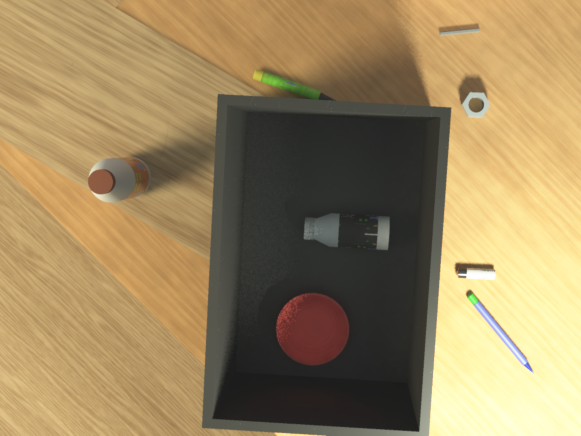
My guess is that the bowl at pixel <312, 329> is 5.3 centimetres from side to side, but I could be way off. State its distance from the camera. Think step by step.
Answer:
True span ≈ 9.8 cm
Edges: (276, 329), (348, 329)
Span in the image = 348 - 276 = 72 px
Focal length ≈ 910 px
Distance from the camera = focal length · true span / span in the image = 910 · 9.8 / 72 = 123.9 cm
